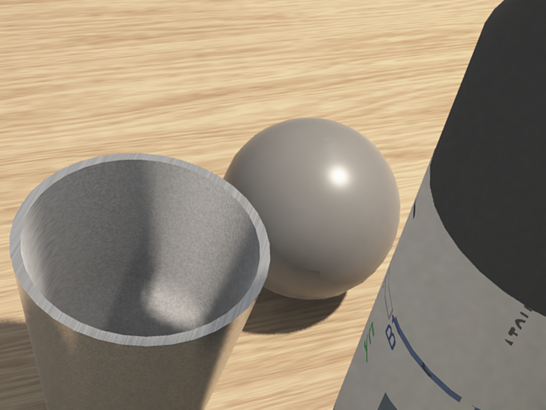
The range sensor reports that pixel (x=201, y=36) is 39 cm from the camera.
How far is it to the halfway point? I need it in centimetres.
19.5
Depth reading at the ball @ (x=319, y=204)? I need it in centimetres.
26
